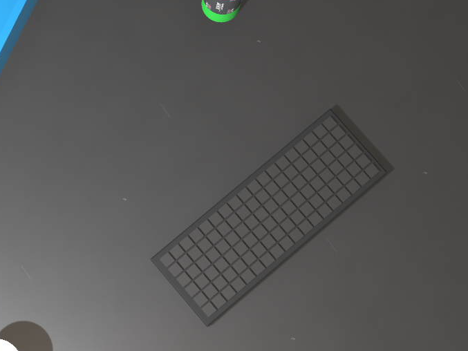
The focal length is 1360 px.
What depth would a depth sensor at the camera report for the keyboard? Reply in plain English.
The keyboard sits about 203 cm away.
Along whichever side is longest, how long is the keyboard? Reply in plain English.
I make the keyboard about 36 cm.
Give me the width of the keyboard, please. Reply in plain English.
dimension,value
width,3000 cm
That 3000 cm doesn't fit this picture. I'd estimate 13 cm.
